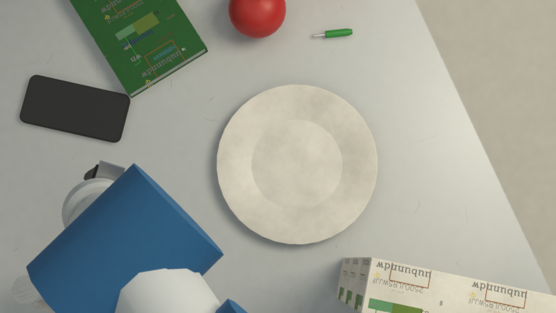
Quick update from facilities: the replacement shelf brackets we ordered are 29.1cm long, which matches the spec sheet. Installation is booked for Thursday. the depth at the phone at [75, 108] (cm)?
About 100.6cm

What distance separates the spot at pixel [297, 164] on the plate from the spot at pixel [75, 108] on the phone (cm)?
About 32cm

